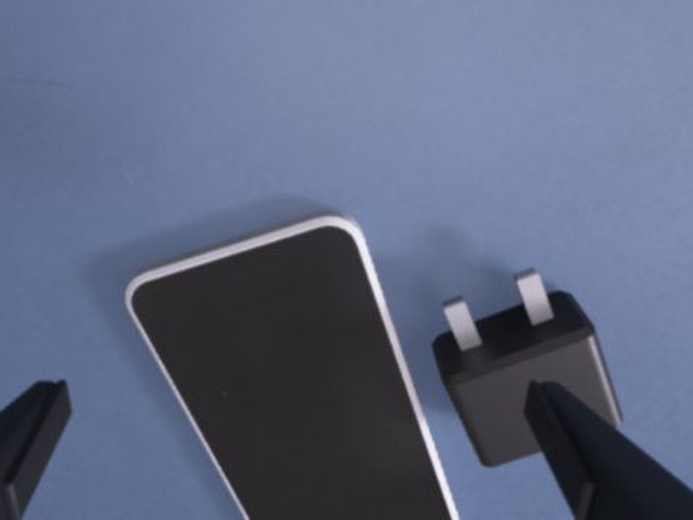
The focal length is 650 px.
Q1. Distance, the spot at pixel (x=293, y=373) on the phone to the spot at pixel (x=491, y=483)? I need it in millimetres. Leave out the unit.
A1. 94

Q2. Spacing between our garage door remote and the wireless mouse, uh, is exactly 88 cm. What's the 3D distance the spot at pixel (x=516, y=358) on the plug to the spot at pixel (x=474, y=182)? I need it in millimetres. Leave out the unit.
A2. 52

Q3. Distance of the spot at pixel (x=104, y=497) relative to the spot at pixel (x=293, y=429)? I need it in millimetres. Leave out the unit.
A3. 84

